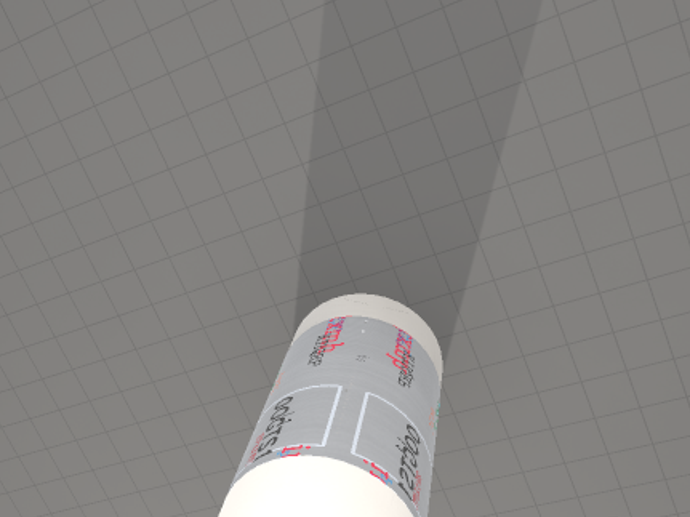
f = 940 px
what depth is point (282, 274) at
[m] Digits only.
0.27

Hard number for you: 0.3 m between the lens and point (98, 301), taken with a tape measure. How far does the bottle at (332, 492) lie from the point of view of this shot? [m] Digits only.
0.2

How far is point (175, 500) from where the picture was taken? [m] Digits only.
0.33

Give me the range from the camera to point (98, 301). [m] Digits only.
0.3

